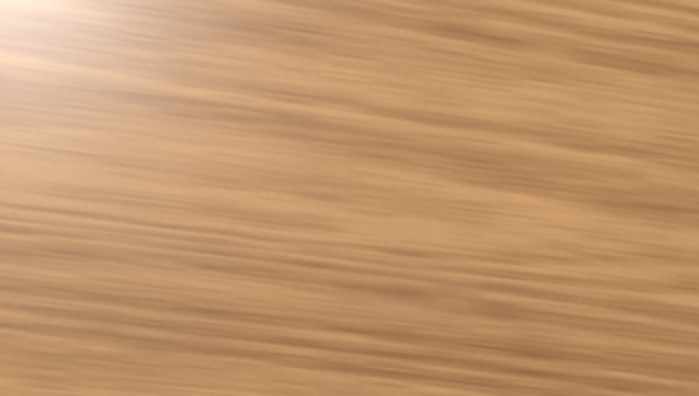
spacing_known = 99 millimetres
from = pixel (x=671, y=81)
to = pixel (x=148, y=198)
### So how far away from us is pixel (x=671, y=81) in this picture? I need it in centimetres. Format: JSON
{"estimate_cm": 21.4}

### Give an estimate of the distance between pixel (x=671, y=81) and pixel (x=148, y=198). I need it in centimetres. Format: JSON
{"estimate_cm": 9.9}

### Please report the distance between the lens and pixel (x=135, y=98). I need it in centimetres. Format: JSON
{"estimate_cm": 19.9}

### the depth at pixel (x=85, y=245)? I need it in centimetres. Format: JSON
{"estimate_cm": 20.5}

